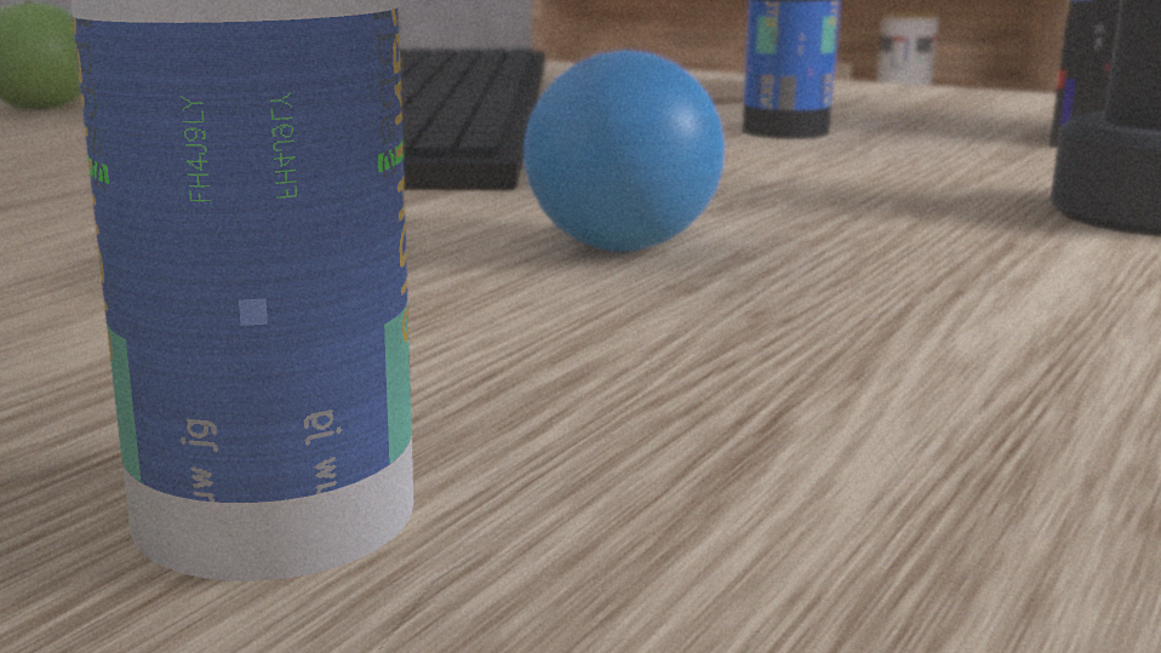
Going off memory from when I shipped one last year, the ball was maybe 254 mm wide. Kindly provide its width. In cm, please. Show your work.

Distance from the camera ≈ 38.4 cm
Edge pixels: (552, 222), (695, 79)
Size in pixels = sqrt((695 - 552)^2 + (222 - 79)^2) = 202 px
Focal length ≈ 1190 px
Physical size = distance from the camera * size in pixels / focal length = 38.4 * 202 / 1190 = 6.5 cm
